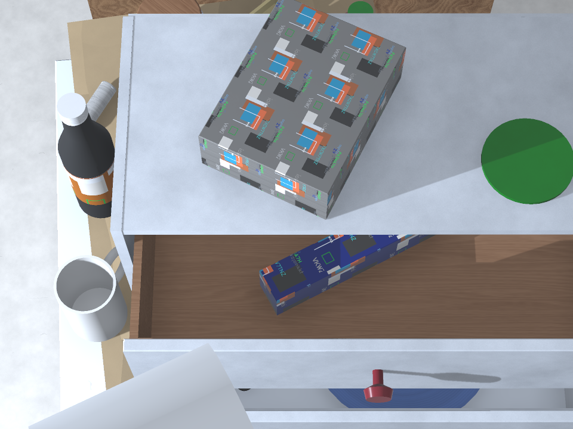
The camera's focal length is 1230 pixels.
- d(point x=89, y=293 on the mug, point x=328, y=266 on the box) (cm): 34
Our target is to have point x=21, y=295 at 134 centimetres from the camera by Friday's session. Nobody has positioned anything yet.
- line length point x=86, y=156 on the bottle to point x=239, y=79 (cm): 27
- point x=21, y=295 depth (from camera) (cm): 243
